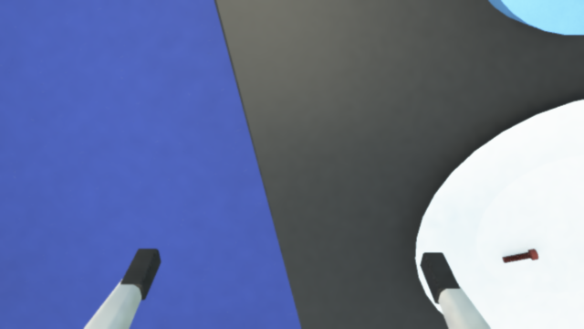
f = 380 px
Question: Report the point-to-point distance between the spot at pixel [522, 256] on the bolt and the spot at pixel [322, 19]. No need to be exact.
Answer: 21 cm.

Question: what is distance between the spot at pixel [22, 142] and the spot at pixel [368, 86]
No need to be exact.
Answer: 116 cm.

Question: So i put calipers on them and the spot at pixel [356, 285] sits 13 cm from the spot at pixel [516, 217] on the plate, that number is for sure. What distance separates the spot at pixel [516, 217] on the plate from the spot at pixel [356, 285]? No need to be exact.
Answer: 13 cm.

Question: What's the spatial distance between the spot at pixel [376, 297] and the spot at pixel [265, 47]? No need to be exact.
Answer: 22 cm.

